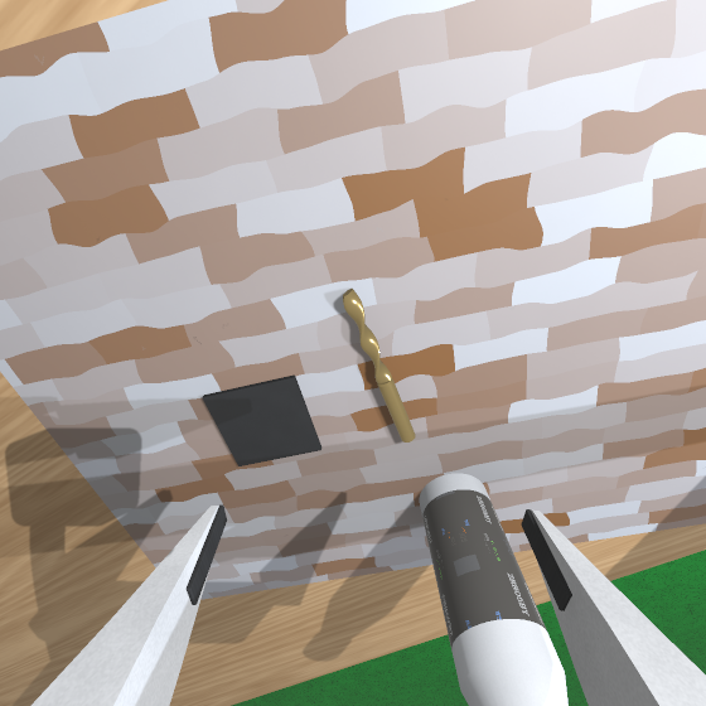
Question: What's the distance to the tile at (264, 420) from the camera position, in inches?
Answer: 9.2 inches or so.

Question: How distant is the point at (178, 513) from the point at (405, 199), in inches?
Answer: Approximately 10.9 inches.

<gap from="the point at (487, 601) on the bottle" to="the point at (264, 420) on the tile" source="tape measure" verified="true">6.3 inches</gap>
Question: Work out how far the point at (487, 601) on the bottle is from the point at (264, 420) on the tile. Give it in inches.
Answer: 6.3 inches

